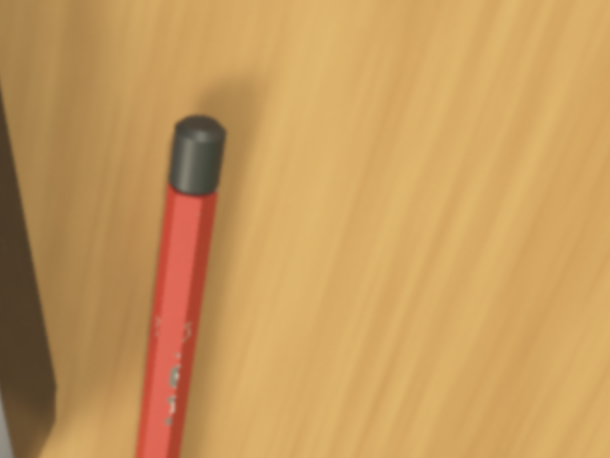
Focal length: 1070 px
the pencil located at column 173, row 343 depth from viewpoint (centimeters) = 16.6
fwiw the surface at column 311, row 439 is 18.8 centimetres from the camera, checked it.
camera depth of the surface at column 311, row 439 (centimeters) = 18.8
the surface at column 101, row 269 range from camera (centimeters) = 17.4
